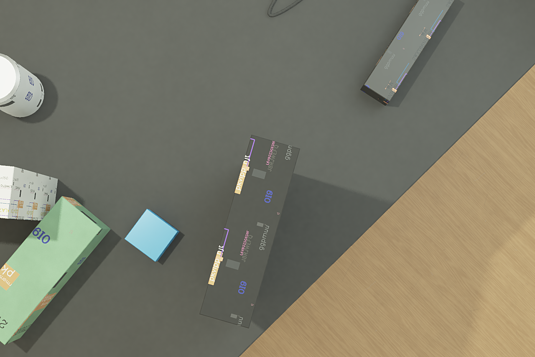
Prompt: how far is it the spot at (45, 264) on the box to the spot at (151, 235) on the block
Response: 0.146 m.

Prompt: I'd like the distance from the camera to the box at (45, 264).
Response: 1.01 m.

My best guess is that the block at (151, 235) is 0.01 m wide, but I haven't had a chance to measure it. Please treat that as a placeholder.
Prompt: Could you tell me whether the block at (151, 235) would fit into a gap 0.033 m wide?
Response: No.

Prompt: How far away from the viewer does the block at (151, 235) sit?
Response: 1.057 m.

